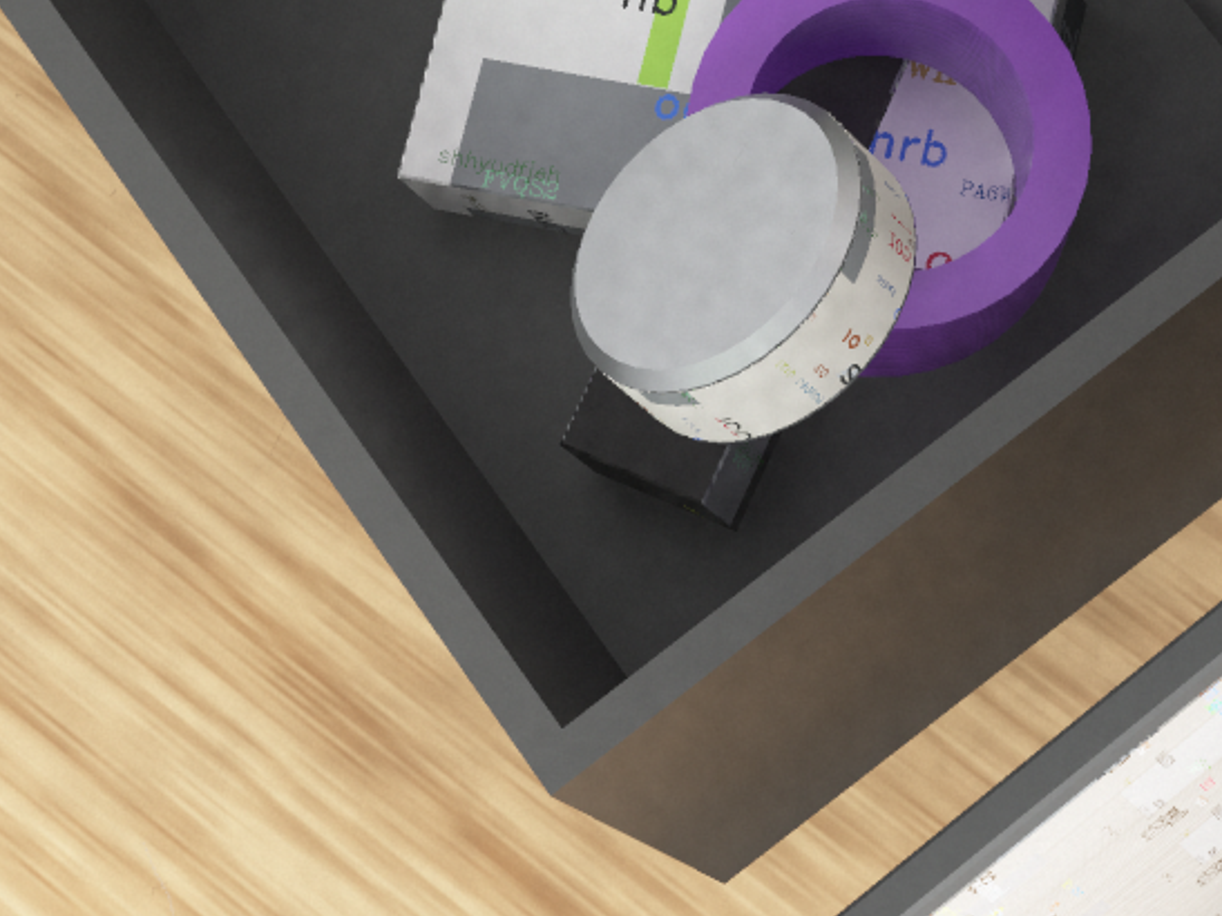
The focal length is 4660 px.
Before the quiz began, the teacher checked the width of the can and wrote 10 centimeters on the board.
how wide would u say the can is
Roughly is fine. 10 centimeters
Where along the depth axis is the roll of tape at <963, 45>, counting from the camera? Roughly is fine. about 151 centimeters
